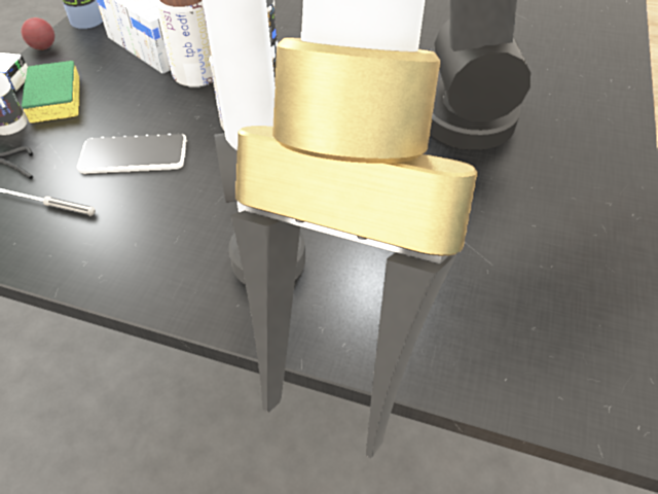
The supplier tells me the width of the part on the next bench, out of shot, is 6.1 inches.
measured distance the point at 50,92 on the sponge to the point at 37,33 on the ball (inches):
6.7
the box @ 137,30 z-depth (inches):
36.4
